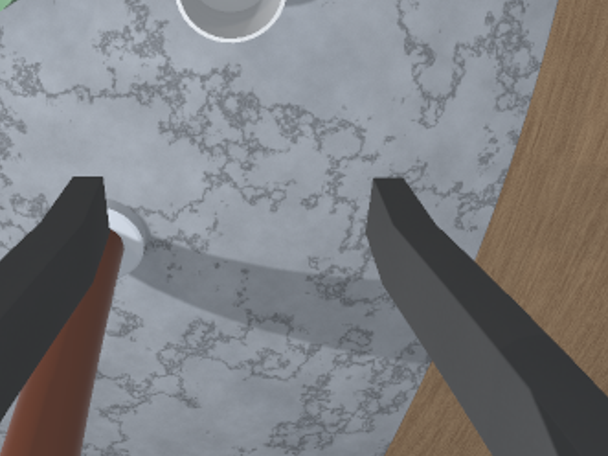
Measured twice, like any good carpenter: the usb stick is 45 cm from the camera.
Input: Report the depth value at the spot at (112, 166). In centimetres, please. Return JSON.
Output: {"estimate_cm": 51.9}
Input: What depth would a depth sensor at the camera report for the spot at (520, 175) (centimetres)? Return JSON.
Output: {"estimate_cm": 161.9}
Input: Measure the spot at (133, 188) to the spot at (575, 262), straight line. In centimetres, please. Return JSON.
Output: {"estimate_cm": 172.9}
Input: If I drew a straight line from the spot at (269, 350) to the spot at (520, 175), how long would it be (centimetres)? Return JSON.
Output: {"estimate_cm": 120}
